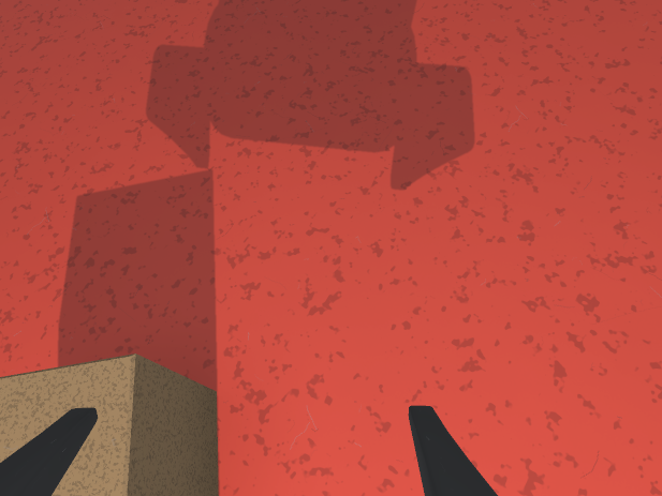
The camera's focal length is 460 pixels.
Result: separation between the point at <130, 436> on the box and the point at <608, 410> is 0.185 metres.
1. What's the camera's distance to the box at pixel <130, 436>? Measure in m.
0.141 metres
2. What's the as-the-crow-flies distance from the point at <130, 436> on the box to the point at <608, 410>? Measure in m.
0.185 metres
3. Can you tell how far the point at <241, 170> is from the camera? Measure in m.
0.277 metres
